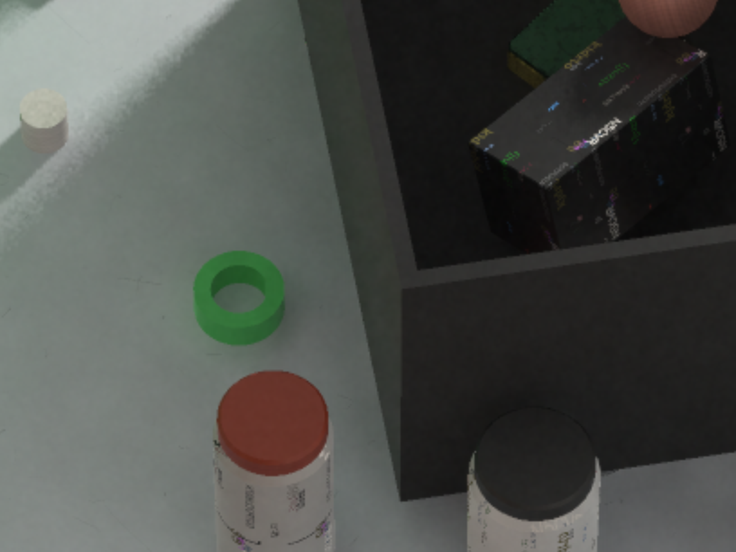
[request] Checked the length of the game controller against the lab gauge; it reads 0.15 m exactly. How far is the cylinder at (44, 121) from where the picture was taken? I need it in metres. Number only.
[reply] 4.04
